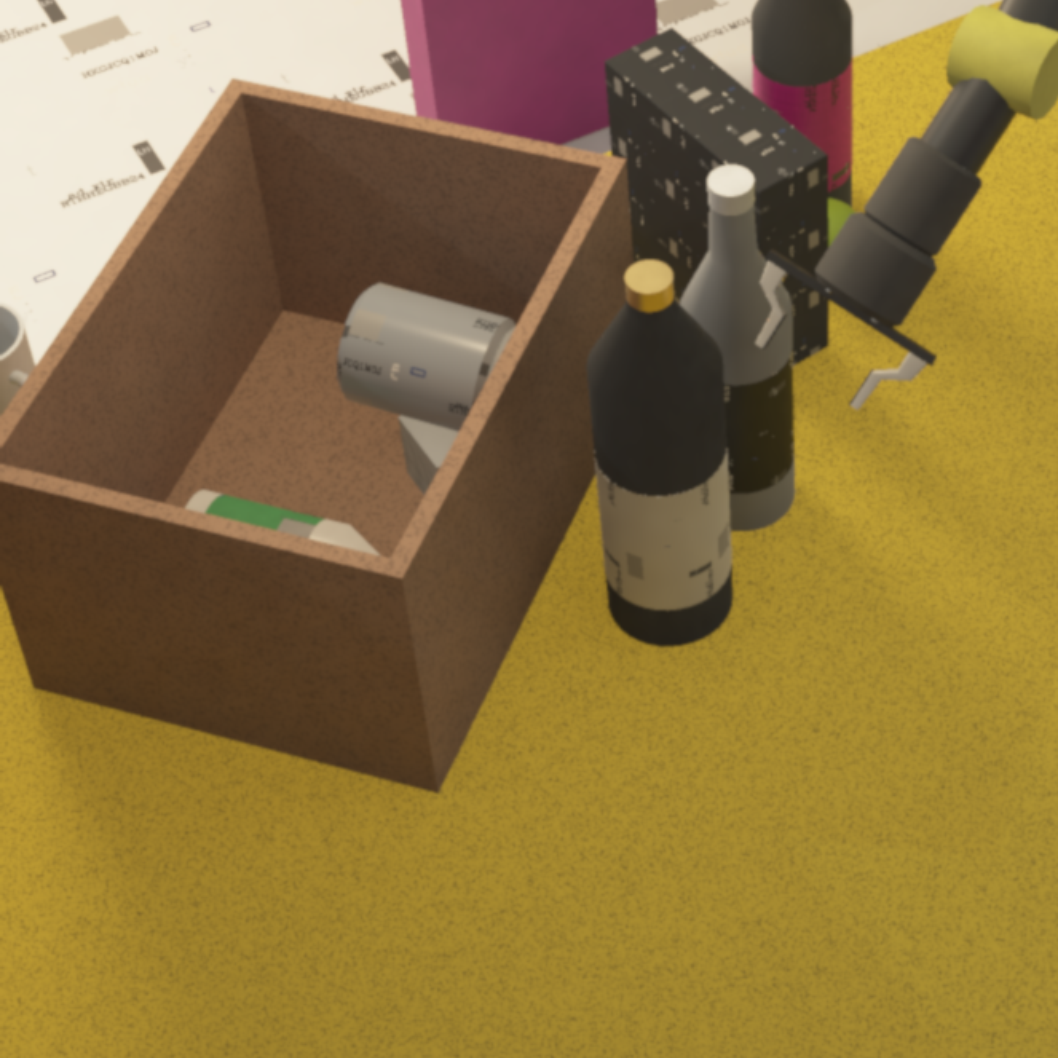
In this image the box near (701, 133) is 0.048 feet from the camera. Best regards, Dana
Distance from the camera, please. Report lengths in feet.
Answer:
It looks closer to 7 feet, so I'd double-check that 0.048 feet.
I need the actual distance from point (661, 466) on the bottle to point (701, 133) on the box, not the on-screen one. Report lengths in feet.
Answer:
~1 foot
